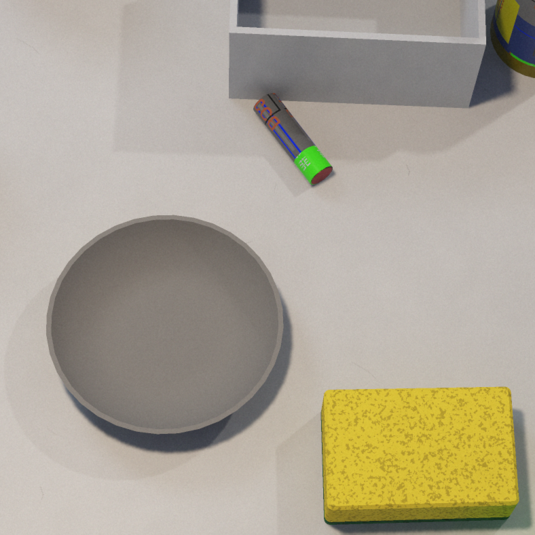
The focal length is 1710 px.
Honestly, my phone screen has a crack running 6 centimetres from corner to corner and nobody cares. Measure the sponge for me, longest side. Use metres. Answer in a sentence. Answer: The true length of the sponge, not its pixel size, is 0.116 m.
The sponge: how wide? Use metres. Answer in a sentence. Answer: The physical width of the sponge comes out to 0.08 m.
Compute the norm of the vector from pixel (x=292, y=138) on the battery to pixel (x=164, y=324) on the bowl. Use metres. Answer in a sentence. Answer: The distance from pixel (x=292, y=138) on the battery to pixel (x=164, y=324) on the bowl is 0.148 m.
